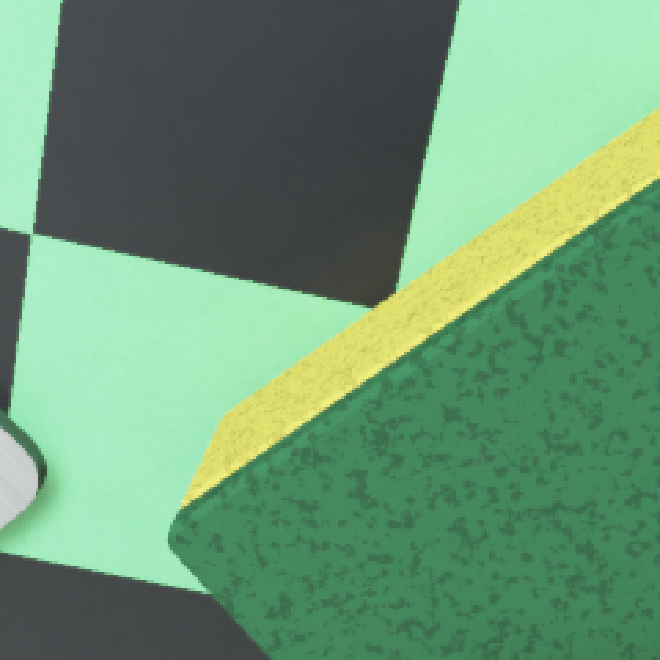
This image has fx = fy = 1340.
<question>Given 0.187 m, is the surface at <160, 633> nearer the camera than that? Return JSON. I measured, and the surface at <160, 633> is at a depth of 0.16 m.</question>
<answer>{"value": true}</answer>
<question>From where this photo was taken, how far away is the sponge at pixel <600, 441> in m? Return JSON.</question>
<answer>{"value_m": 0.116}</answer>
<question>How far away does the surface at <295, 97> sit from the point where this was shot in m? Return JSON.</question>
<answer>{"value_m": 0.136}</answer>
